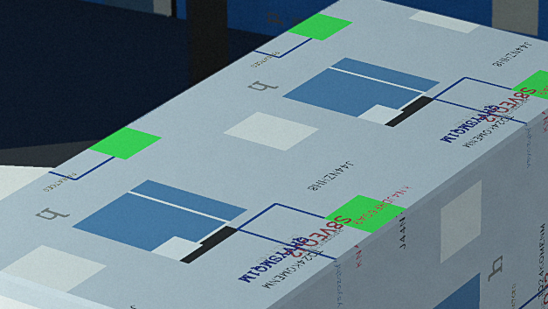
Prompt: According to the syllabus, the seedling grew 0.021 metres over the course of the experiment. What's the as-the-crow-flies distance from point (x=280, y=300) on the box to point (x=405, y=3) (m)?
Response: 3.236 metres.

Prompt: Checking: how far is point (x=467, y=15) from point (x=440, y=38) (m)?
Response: 3.106 metres.

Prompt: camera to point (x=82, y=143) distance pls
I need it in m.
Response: 0.946 metres.

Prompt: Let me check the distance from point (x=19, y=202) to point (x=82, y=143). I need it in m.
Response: 0.455 metres.

